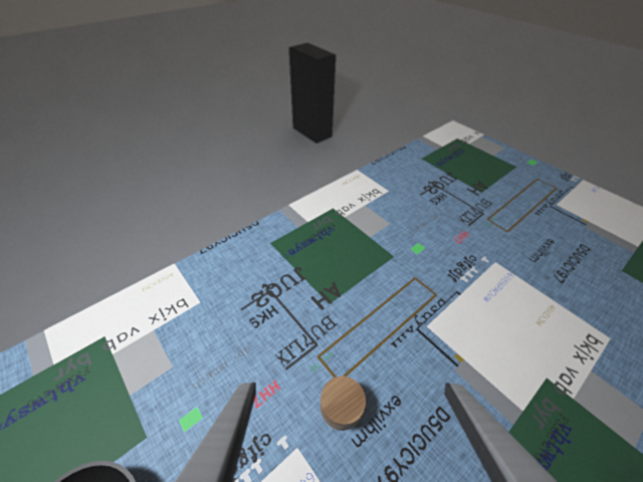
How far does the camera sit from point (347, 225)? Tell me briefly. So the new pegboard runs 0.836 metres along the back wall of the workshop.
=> Somewhere near 0.472 metres.
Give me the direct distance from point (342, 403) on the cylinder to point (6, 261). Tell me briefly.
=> About 1.574 metres.
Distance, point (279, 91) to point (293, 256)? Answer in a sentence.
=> The distance is about 2.2 metres.
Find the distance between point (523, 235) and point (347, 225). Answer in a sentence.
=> That's roughly 0.256 metres.
